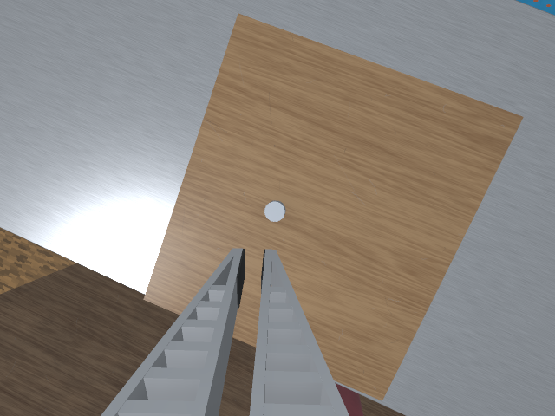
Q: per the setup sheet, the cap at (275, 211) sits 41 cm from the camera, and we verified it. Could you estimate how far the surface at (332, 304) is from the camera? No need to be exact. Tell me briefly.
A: That's 43 cm.
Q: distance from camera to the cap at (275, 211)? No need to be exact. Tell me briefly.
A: It's 41 cm, as stated.
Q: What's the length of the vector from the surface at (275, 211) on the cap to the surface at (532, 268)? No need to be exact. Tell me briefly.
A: Straight line: 34 cm.
